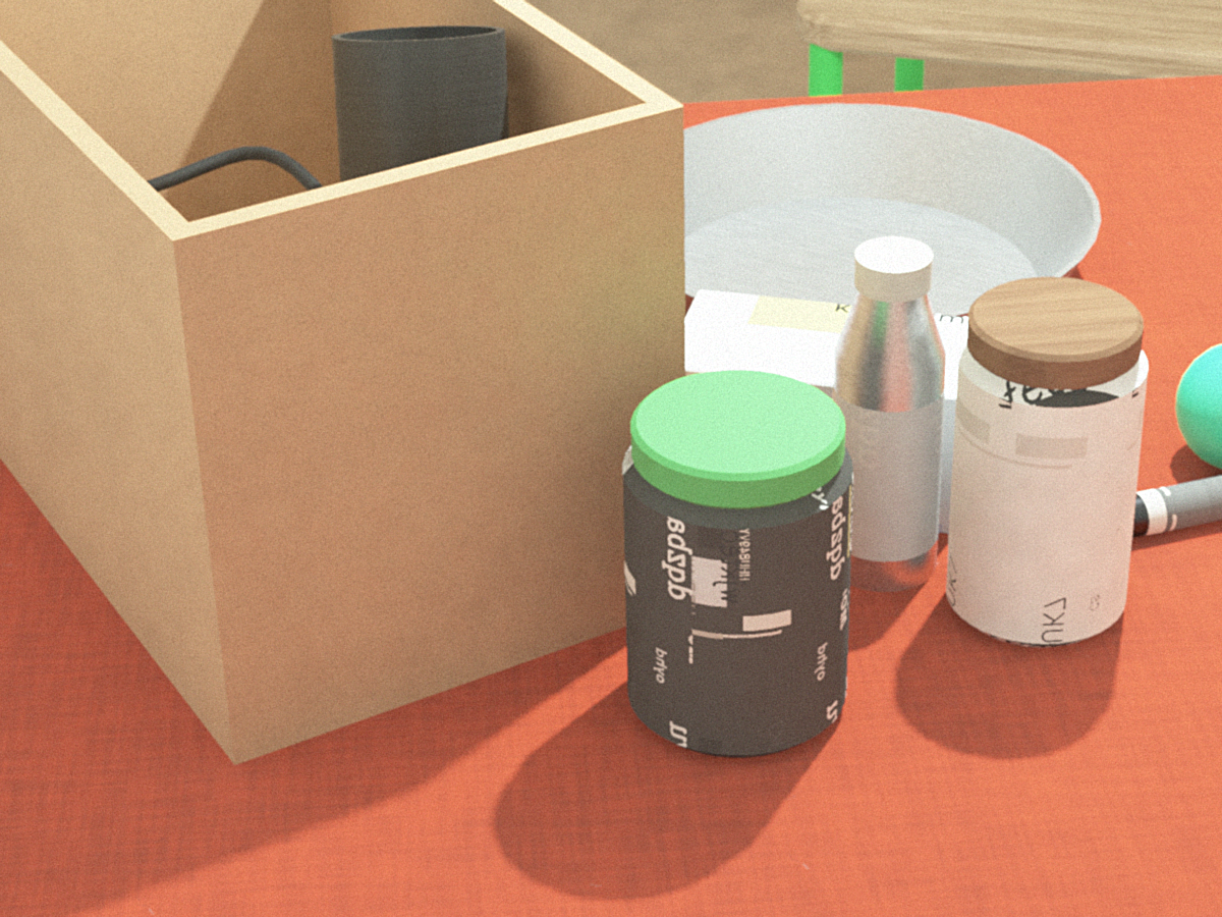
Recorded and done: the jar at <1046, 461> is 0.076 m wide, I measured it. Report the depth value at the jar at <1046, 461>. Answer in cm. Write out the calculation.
Actual size ≈ 7.6 cm (from the question)
Opposite edges: (953, 457), (1137, 466)
Size in the image = sqrt((1137 - 953)^2 + (466 - 457)^2) = 184 px
Focal length ≈ 2700 px
Depth = focal length * actual size / size in the image = 2700 * 7.6 / 184 = 111.5 cm
